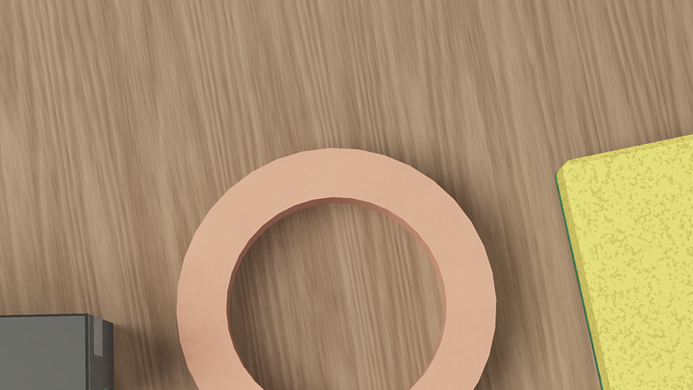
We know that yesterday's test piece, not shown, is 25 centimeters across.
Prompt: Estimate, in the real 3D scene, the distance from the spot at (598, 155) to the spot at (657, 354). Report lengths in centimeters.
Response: 7.1

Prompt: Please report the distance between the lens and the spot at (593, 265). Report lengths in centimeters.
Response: 77.5

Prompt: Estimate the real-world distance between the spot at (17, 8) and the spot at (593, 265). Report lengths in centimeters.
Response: 22.6

